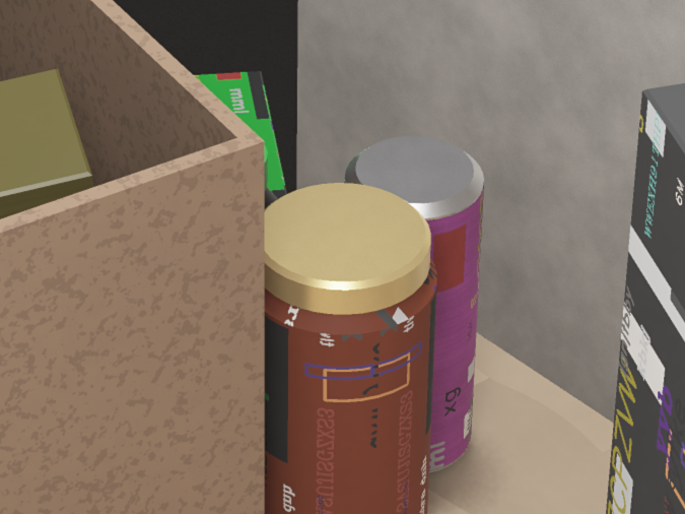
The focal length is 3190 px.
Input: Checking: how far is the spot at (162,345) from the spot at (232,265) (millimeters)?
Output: 37 mm
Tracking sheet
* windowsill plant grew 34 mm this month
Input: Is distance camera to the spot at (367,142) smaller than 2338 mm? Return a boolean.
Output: true
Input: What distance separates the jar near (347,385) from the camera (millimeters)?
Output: 1153 mm
